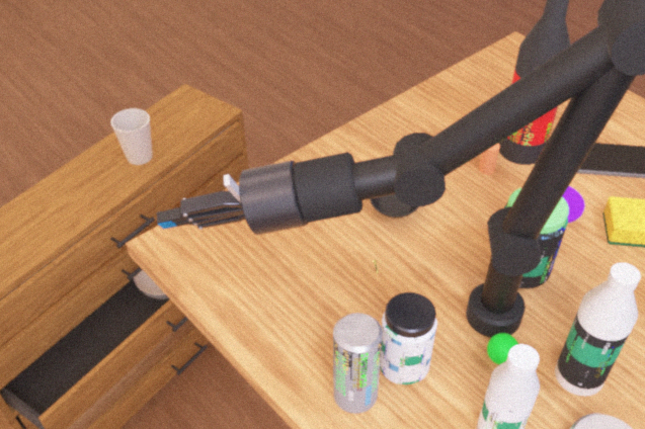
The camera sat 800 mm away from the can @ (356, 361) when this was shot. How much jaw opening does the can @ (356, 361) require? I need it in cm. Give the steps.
Depth = 80.0 cm (as stated)
Endpoints: (333, 363), (379, 363)
Apparent size = 379 - 333 = 46 px
Focal length ≈ 730 px
True size = depth * apparent size / focal length = 80.0 * 46 / 730 = 5.0 cm
